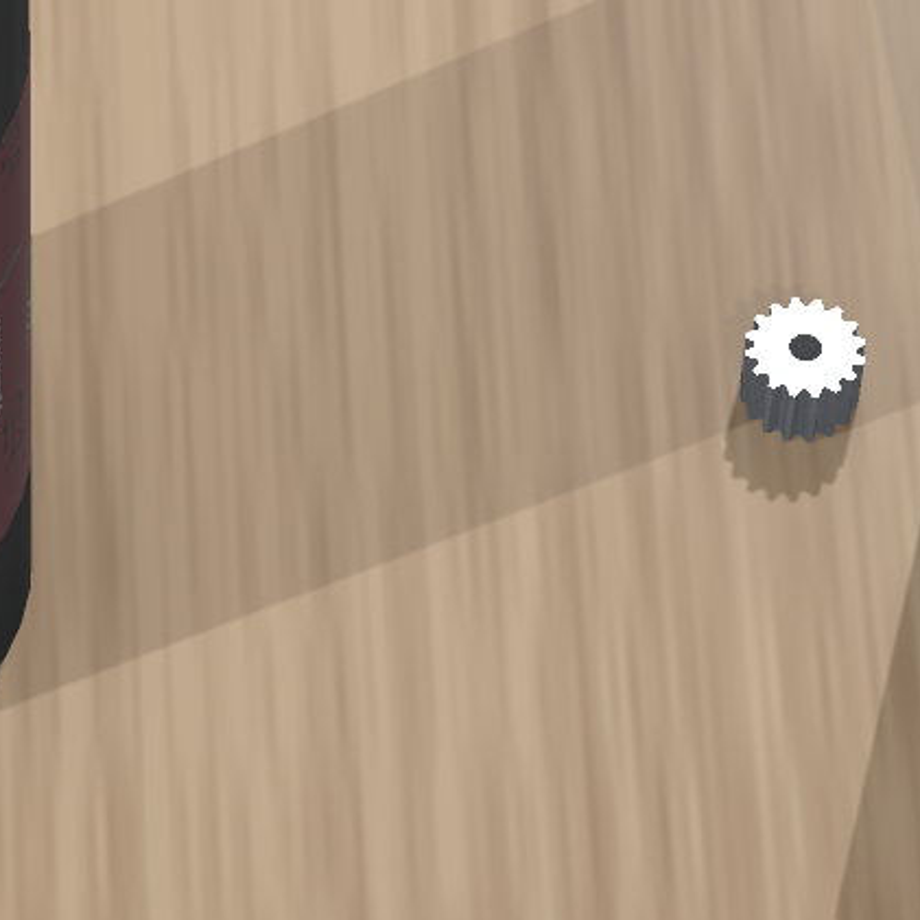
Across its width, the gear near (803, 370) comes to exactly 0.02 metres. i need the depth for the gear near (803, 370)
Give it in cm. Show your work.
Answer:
Physical span ~ 2.0 cm (as stated)
Opposite edges: (744, 362), (859, 378)
Span in the image = sqrt((859 - 744)**2 + (378 - 362)**2) = 116 px
Focal length ~ 7780 px
Distance = focal length * physical span / span in the image = 7780 * 2.0 / 116 = 134.1 cm
